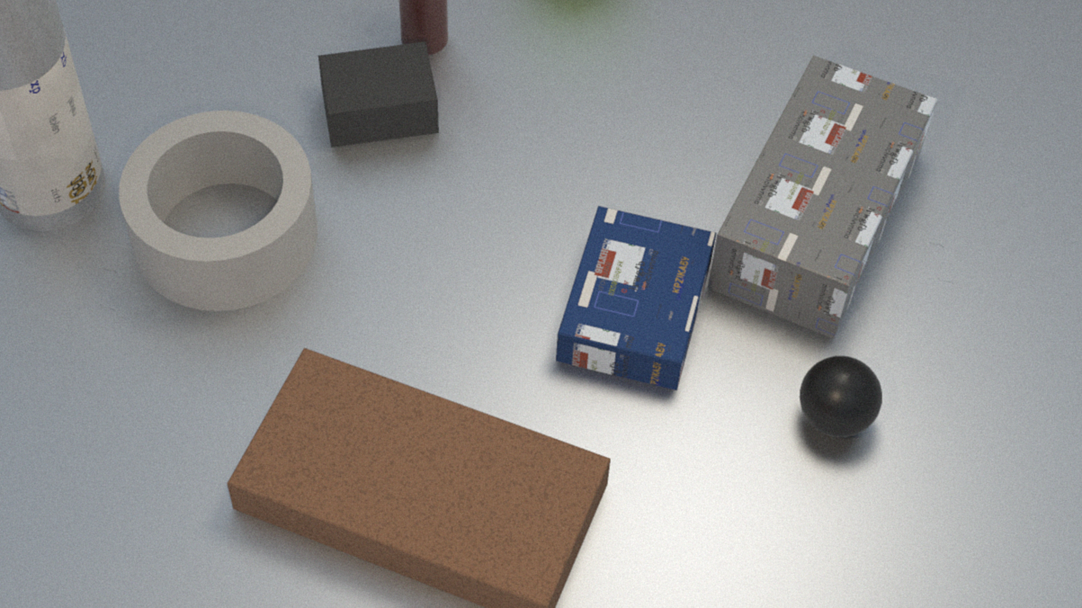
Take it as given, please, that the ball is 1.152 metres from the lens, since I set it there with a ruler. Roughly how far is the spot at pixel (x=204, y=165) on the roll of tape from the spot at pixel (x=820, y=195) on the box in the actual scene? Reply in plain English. It comes to 0.454 metres.
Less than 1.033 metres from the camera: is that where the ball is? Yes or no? no
